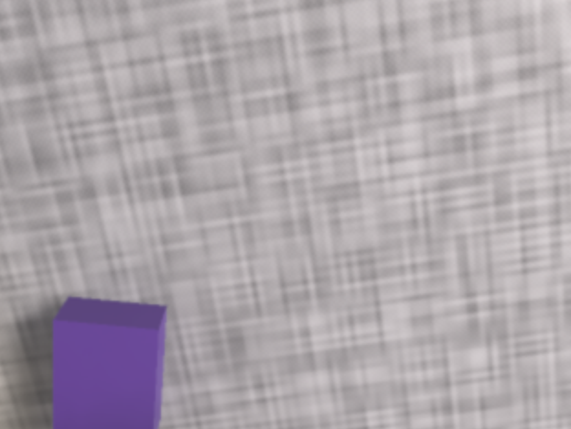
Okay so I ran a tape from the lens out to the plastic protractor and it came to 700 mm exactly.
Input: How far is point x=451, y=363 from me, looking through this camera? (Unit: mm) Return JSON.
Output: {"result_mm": 210}
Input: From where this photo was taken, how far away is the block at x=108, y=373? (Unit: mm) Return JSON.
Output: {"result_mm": 193}
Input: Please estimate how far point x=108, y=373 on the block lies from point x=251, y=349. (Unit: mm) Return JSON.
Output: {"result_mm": 37}
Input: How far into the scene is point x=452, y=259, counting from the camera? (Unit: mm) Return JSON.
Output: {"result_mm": 202}
